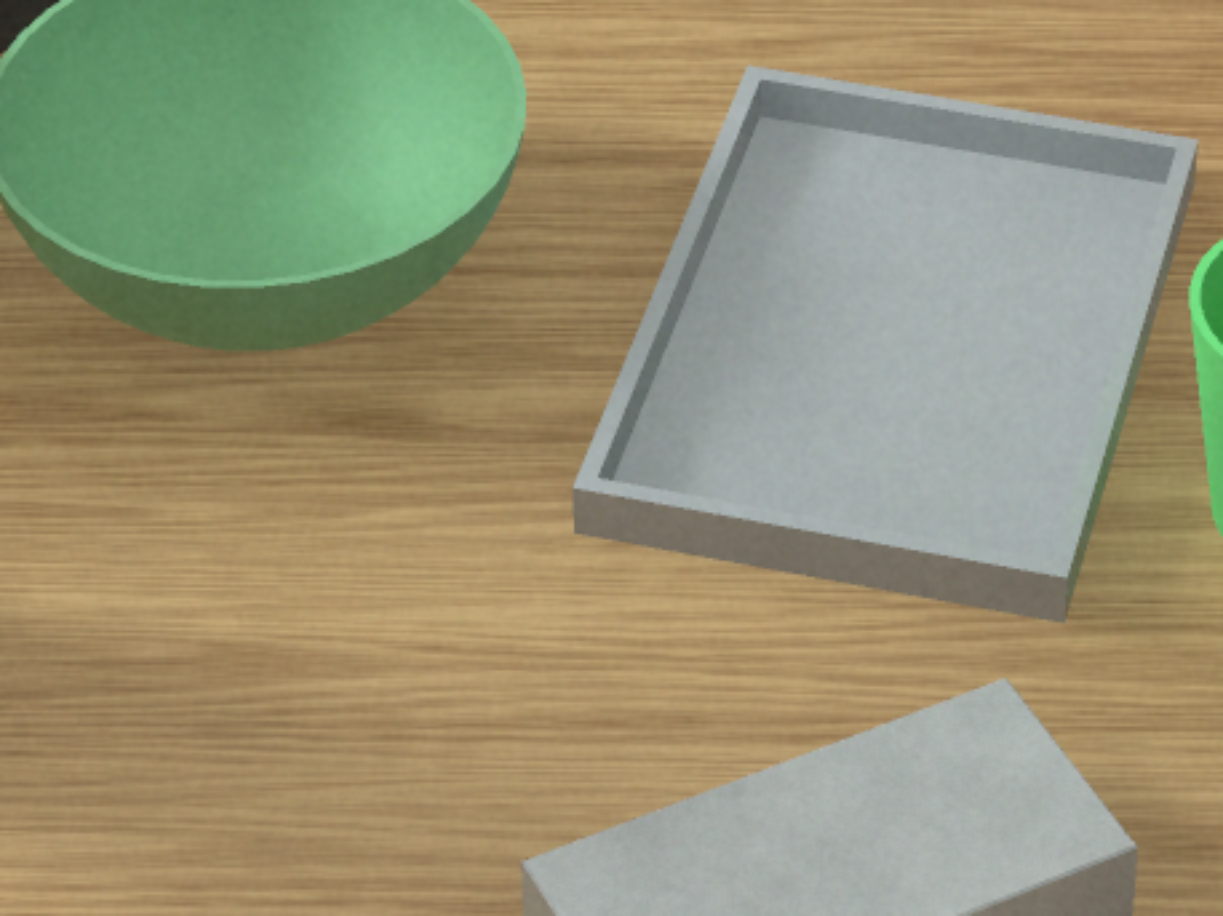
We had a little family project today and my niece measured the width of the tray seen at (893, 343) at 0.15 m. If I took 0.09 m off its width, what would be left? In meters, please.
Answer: 0.06 m
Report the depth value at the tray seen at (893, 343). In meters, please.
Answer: 1.53 m
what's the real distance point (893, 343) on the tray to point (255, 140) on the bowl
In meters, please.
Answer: 0.22 m
